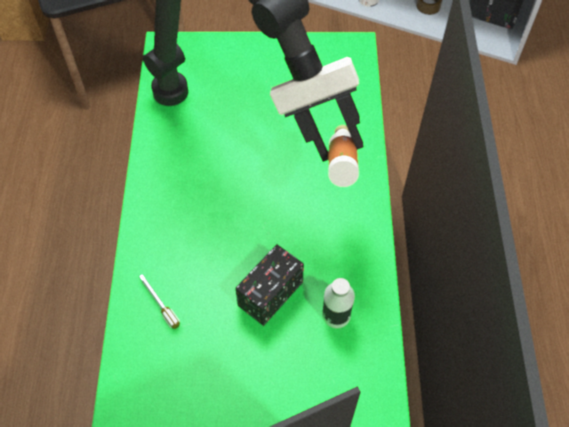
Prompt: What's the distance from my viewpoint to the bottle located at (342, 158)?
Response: about 1172 millimetres

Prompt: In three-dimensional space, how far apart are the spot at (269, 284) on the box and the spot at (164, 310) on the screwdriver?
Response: about 206 millimetres

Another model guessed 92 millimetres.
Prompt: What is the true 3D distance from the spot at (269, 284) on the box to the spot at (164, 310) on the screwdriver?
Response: about 206 millimetres

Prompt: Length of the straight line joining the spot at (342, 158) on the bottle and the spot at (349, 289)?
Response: about 241 millimetres

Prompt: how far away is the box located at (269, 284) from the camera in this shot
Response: about 1291 millimetres

